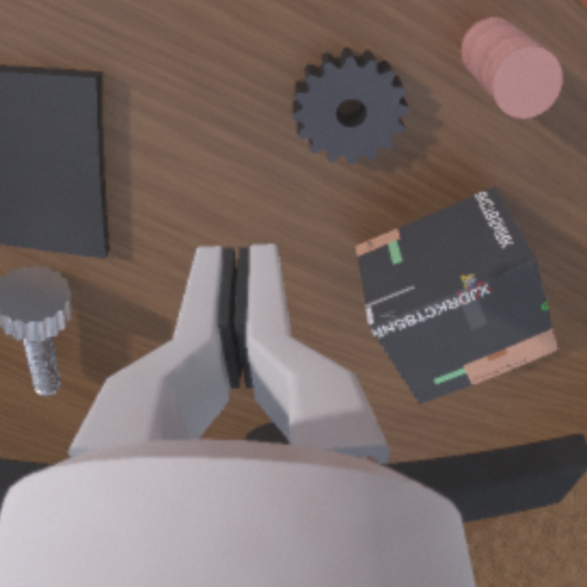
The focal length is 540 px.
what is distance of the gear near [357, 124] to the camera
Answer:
18.9 centimetres
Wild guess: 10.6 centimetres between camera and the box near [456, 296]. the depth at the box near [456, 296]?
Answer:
19.4 centimetres
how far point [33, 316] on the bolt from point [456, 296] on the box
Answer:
17.9 centimetres
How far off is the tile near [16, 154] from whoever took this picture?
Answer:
19.7 centimetres
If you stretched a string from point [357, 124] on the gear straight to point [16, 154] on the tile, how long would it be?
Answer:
13.8 centimetres
